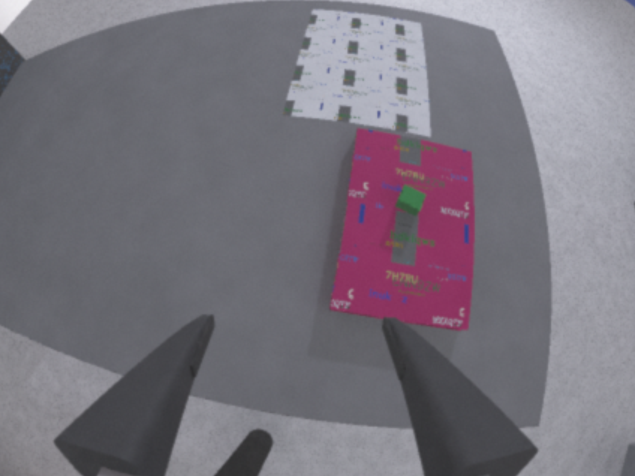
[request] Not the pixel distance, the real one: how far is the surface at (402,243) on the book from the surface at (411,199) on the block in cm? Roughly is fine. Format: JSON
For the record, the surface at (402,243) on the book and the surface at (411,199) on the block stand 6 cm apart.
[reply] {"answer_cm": 6}
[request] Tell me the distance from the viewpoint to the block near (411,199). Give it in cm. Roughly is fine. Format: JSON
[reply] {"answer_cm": 42}
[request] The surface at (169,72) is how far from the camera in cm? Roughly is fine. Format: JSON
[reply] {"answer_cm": 58}
